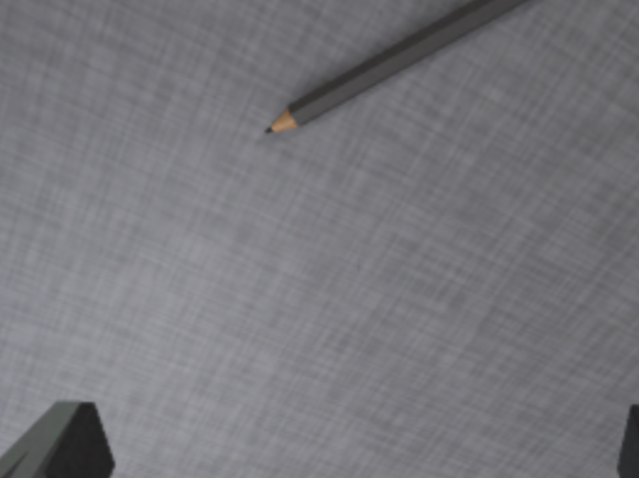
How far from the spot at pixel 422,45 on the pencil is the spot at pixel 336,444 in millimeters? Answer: 229
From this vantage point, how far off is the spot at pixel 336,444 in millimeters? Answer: 416
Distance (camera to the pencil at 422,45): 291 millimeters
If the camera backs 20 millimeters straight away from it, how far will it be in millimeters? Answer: 311
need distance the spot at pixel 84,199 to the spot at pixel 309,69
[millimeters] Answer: 118
